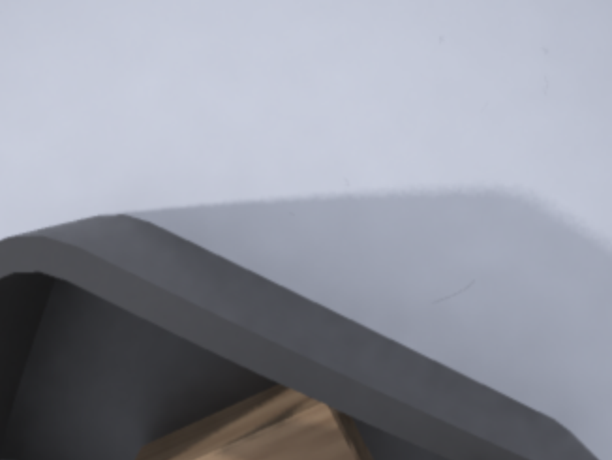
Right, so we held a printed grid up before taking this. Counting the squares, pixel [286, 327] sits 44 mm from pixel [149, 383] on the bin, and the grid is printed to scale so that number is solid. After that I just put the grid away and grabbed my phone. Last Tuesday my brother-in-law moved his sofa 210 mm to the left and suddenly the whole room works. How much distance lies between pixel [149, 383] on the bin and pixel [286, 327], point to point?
The stated value is 44 mm.
